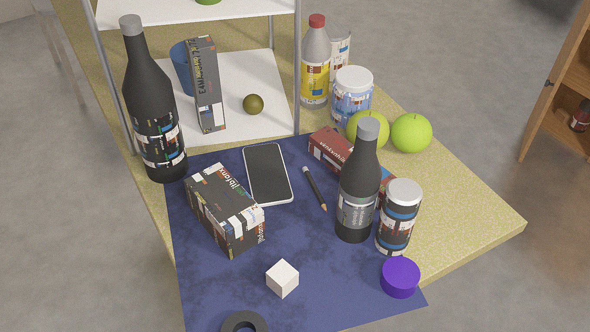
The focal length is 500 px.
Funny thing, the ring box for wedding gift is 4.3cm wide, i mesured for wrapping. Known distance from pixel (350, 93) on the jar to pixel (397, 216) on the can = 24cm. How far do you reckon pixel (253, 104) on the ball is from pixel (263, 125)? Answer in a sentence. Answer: Going straight from pixel (253, 104) on the ball to pixel (263, 125) covers 3.6cm.
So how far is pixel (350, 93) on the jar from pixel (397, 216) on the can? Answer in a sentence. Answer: The segment joining pixel (350, 93) on the jar and pixel (397, 216) on the can has a length of 24cm.
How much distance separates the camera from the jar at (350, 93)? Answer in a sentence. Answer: The z-distance from the camera to the jar at (350, 93) is 73.4cm.
